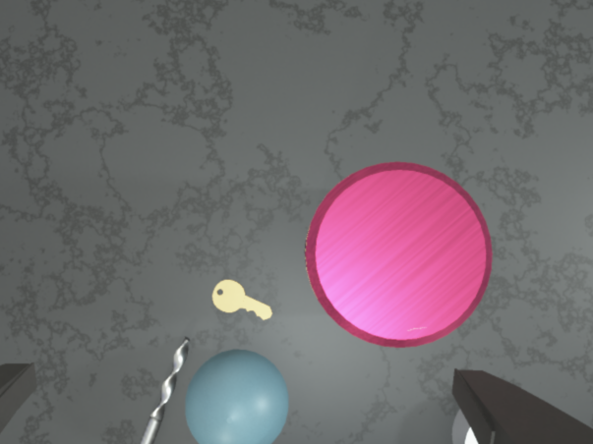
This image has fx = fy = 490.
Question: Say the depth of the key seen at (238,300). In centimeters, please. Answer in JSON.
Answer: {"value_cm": 29.6}

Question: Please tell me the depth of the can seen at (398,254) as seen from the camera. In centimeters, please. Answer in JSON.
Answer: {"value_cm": 19}

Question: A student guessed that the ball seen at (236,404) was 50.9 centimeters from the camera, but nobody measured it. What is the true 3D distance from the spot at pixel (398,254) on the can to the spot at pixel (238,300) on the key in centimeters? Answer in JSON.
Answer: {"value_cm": 13.5}

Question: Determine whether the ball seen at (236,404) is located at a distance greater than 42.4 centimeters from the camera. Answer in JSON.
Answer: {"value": false}

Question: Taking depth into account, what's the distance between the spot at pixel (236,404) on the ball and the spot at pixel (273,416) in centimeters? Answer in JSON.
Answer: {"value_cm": 2.2}

